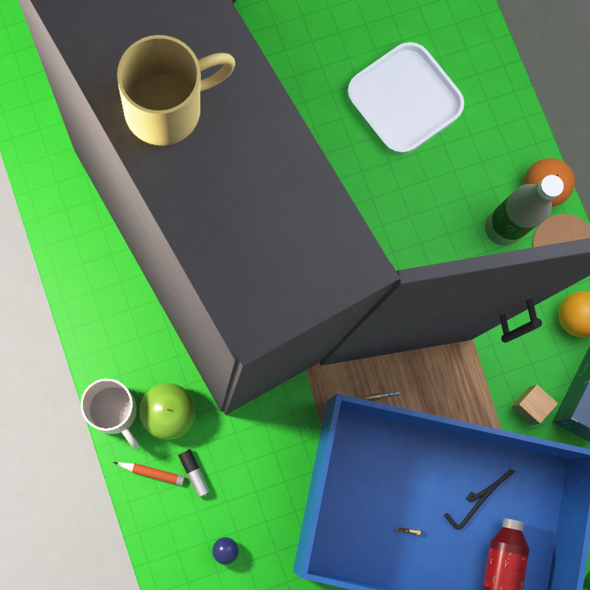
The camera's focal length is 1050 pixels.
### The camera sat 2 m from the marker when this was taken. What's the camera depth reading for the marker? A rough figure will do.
2 m.

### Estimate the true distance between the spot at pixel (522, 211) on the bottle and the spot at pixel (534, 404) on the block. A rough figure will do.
0.4 m.

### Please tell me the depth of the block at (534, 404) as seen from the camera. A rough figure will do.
2 m.

